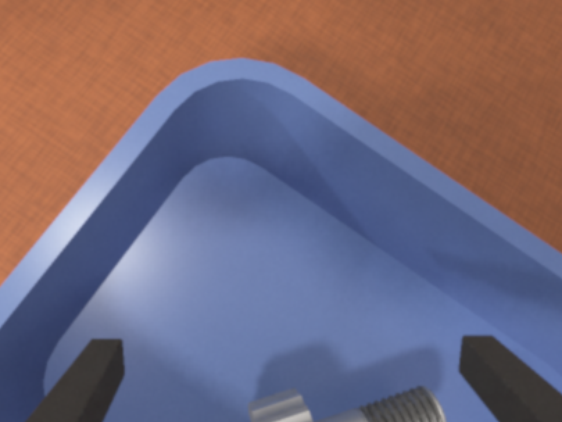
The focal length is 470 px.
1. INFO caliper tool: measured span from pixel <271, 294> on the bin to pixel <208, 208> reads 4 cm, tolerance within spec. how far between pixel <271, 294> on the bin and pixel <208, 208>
4 cm
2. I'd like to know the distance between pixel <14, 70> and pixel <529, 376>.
19.3 cm
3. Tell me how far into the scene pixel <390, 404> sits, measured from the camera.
14.9 cm
